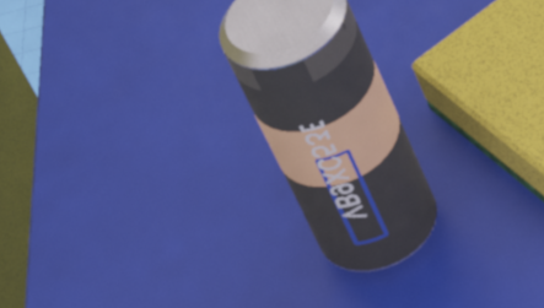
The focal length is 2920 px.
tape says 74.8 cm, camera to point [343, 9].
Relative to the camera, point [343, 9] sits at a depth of 74.8 cm.
